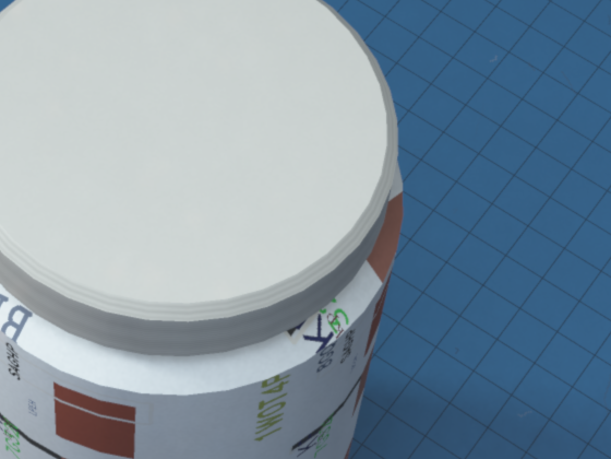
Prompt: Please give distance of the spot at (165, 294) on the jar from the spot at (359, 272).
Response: about 38 millimetres

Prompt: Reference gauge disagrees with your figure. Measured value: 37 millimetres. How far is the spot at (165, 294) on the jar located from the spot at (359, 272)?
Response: 37 millimetres

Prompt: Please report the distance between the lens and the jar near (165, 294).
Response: about 298 millimetres

